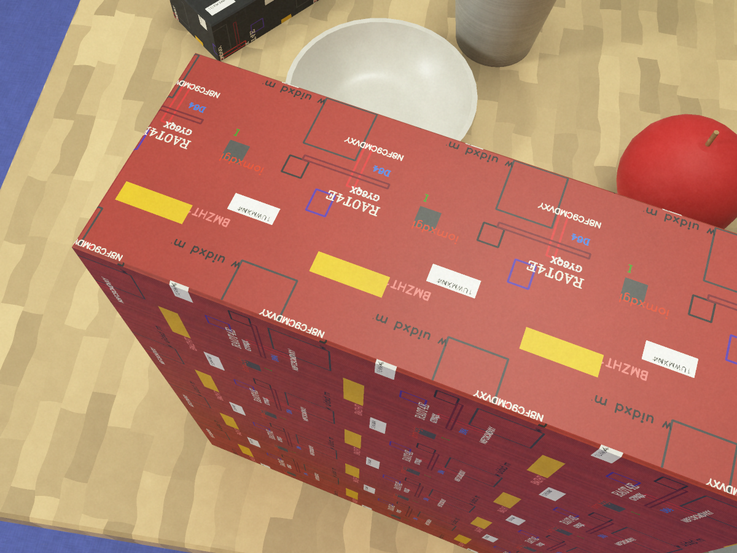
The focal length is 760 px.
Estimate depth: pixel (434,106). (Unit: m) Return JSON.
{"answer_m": 0.452}
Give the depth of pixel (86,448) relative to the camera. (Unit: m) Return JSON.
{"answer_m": 0.368}
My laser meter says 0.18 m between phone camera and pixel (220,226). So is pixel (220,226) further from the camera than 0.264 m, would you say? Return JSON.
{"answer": false}
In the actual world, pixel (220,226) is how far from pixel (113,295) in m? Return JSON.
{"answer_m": 0.041}
